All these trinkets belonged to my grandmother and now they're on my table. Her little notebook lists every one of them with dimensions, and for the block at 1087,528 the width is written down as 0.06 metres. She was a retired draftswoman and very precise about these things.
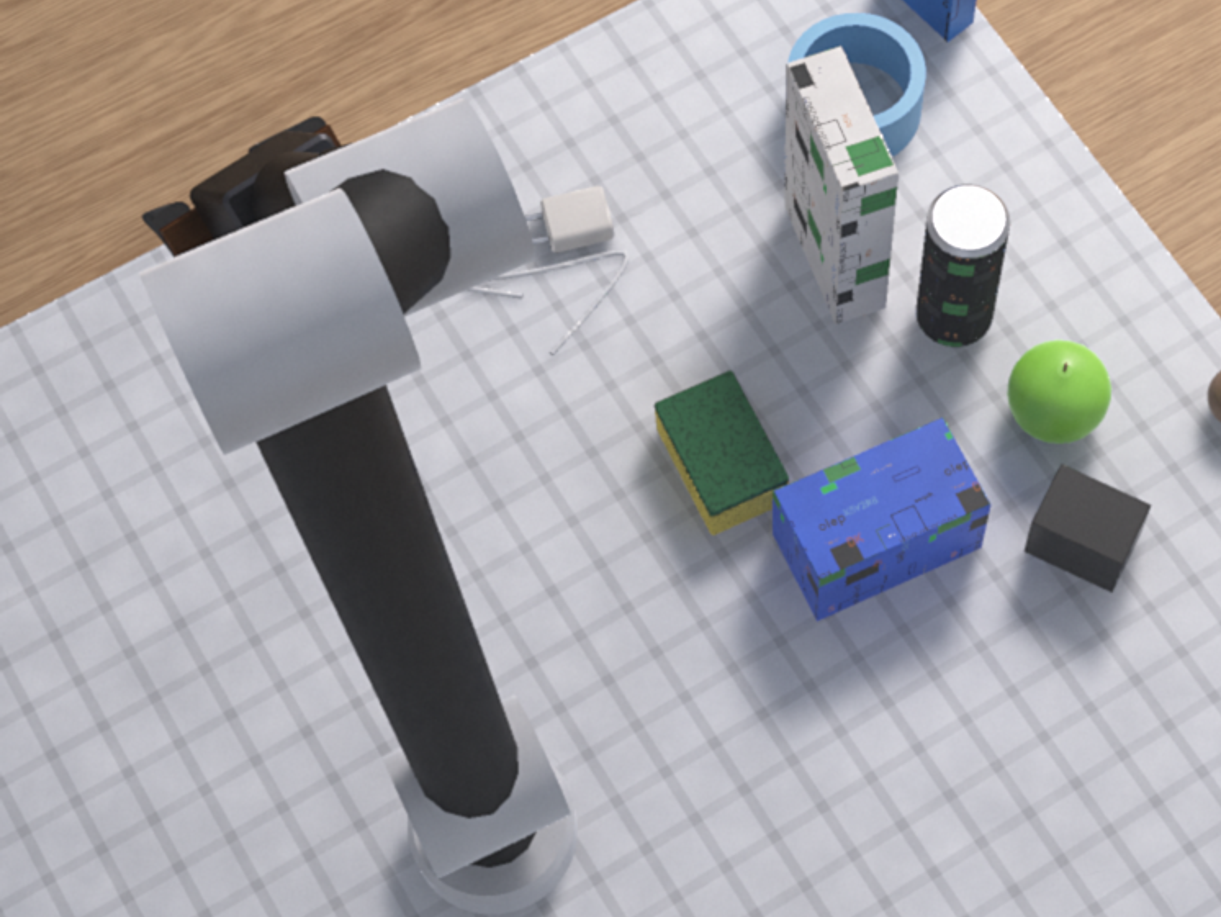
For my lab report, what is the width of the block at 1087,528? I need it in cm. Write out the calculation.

Actual span = 6.0 cm (your figure)
There's nothing to calculate: the width is 6.0 cm.
